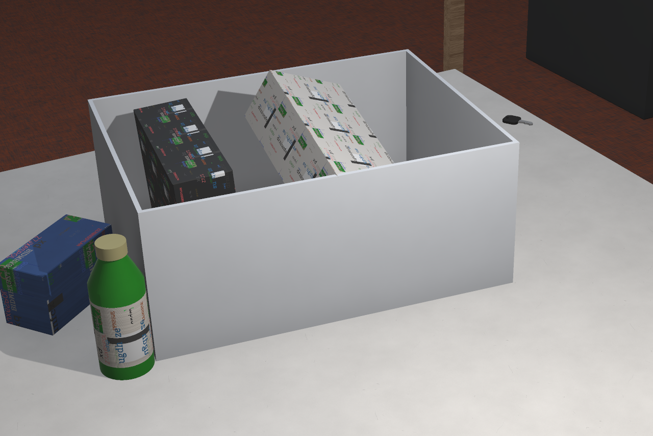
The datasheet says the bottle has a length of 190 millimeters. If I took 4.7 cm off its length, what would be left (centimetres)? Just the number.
14.3
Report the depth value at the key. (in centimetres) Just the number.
215.3
